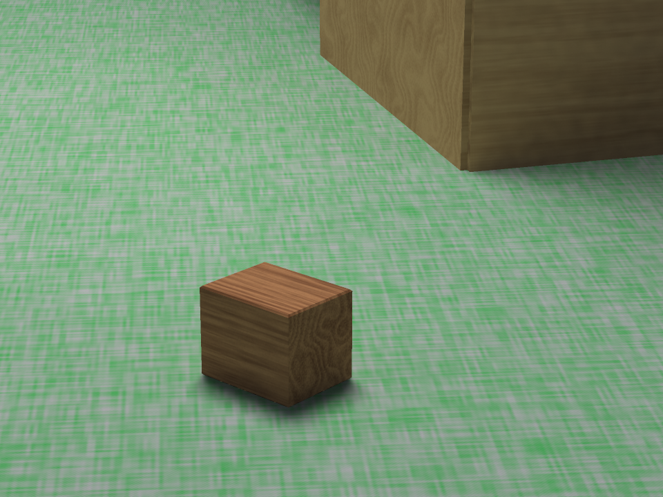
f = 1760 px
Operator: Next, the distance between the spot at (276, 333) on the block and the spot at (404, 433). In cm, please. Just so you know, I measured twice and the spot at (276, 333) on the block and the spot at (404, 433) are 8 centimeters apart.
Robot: 8
